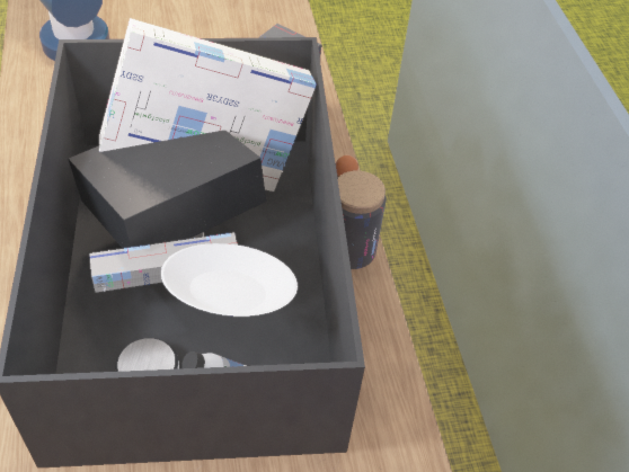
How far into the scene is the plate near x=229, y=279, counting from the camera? approx. 102.6cm
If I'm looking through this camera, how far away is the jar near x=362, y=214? approx. 113.8cm
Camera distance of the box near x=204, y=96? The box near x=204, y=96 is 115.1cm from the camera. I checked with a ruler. 115.1cm
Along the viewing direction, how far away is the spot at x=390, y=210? approx. 218.1cm
